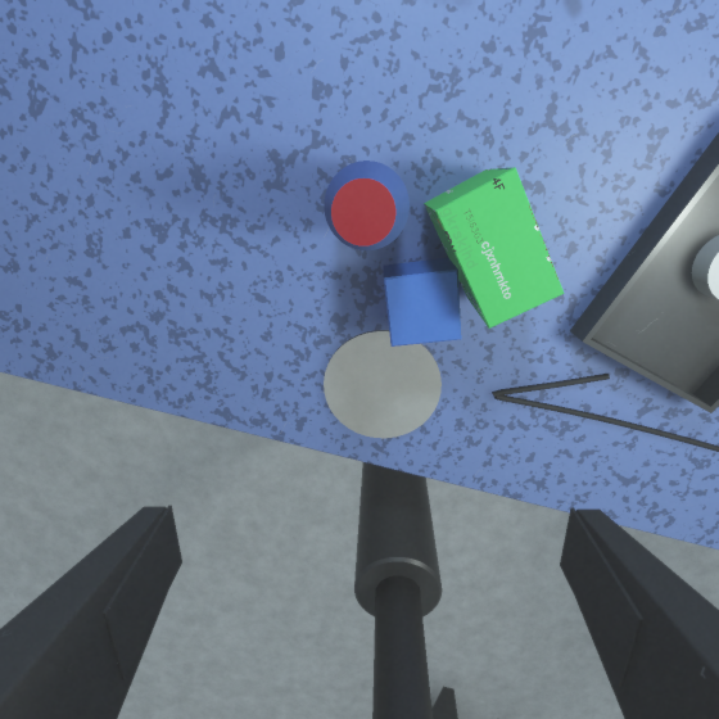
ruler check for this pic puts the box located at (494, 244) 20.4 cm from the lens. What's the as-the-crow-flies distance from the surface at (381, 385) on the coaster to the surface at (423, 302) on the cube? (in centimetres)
7.6 centimetres
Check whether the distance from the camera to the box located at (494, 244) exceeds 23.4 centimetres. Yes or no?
no
